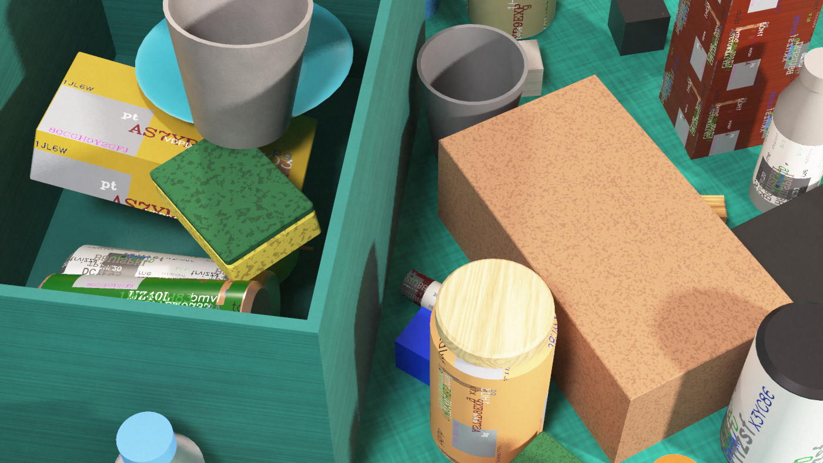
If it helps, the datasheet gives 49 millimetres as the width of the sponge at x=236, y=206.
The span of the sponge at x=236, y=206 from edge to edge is 49 millimetres.
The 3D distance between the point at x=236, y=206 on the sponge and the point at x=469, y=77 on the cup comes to 198 millimetres.
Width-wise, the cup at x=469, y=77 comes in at 61 millimetres.
